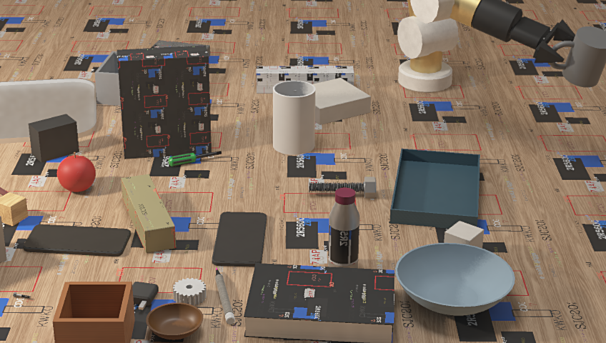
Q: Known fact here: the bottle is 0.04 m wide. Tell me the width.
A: 0.04 m
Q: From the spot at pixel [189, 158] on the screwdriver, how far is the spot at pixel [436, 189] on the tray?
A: 0.4 m
